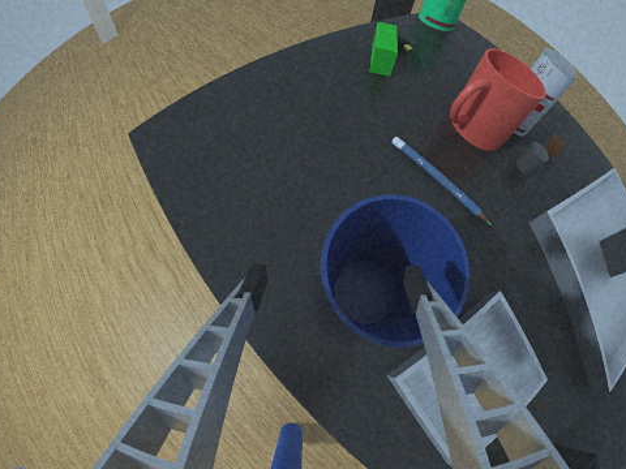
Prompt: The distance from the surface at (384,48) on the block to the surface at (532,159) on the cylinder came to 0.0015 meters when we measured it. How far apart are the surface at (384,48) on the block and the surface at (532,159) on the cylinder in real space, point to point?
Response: About 0.232 meters, going by the photo. Is 0.0015 meters a typo?

